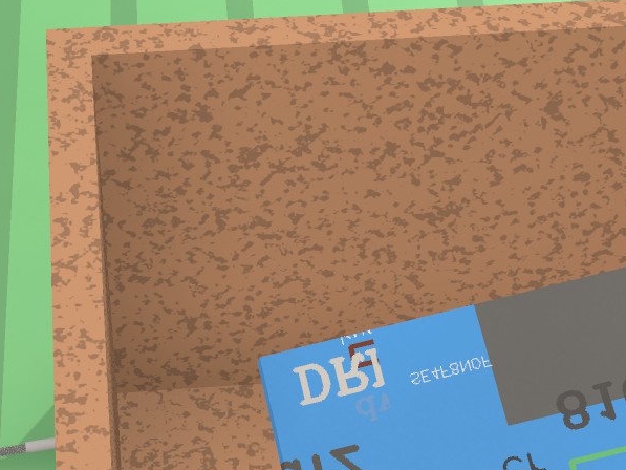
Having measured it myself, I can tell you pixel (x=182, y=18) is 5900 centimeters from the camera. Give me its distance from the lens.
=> Roughly 61.6 centimeters. The 5900 centimeters figure must have the wrong number or unit.
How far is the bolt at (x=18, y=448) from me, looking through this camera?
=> 48 centimeters
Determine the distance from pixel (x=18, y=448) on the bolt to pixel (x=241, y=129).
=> 11.1 centimeters
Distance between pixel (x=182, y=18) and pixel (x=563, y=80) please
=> 21.1 centimeters
